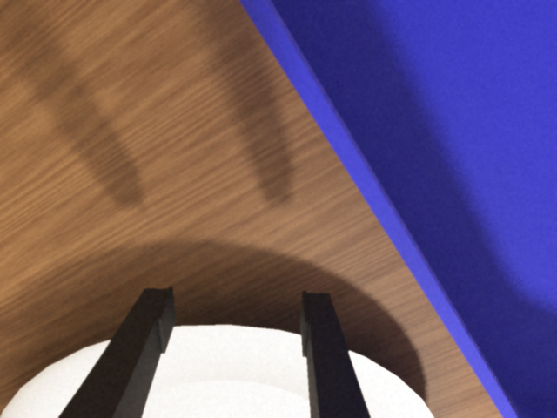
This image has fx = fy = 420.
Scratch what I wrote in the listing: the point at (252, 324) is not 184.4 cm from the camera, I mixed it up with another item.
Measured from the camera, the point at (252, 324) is 15.7 cm away.
